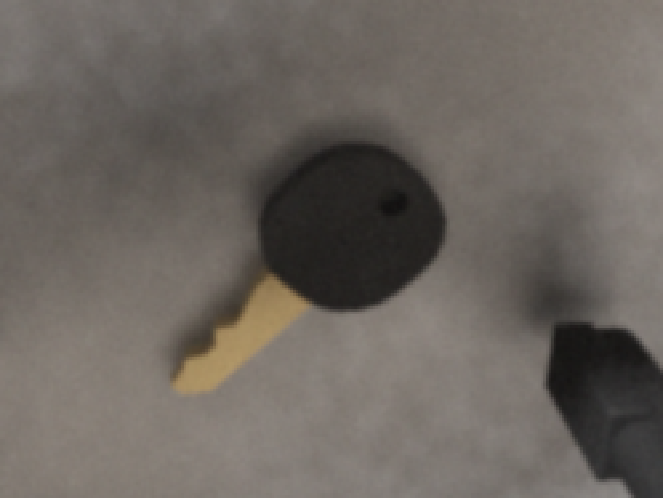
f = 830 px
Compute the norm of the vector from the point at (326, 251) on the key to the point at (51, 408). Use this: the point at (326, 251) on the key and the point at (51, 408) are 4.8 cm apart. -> 4.8 cm.
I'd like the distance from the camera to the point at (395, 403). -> ~13.2 cm.
